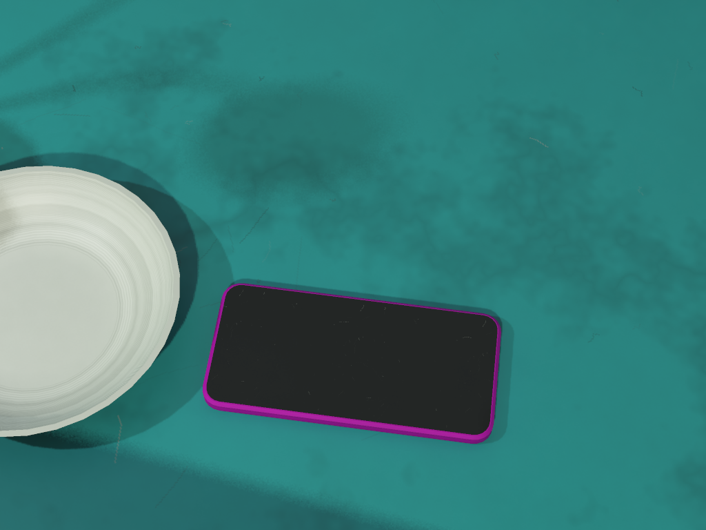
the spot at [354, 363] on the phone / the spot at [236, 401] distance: 6.1cm
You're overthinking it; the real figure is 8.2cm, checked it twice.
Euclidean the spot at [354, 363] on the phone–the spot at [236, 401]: 8.2cm
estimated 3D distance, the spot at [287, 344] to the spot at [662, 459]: 25.5cm
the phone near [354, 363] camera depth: 78.2cm
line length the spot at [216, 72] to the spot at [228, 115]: 4.3cm
